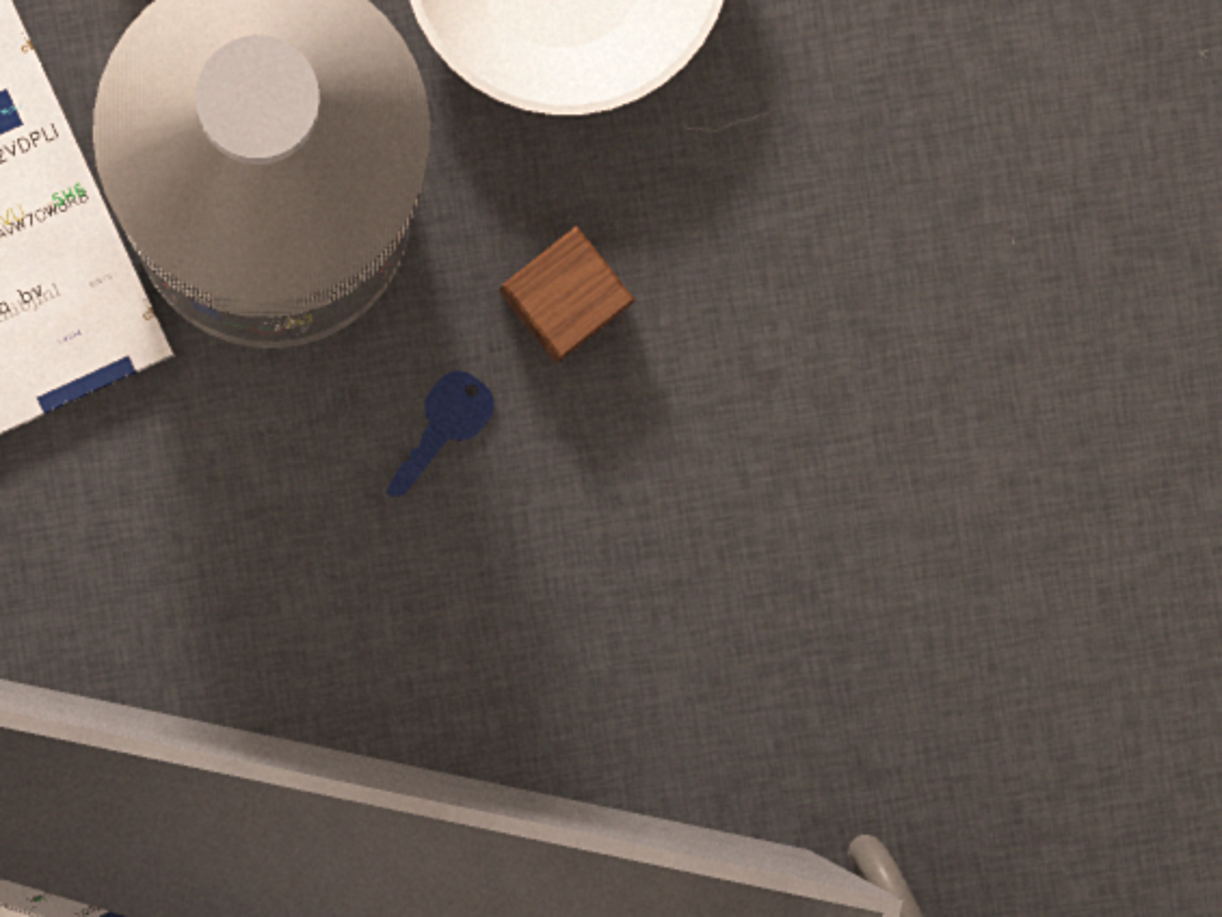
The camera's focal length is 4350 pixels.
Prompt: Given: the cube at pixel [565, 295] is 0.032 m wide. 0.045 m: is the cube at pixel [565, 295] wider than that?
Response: No.

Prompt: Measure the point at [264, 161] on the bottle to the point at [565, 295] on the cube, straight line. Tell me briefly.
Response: 0.308 m

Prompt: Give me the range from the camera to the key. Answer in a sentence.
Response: The camera is 1.456 m from the key.

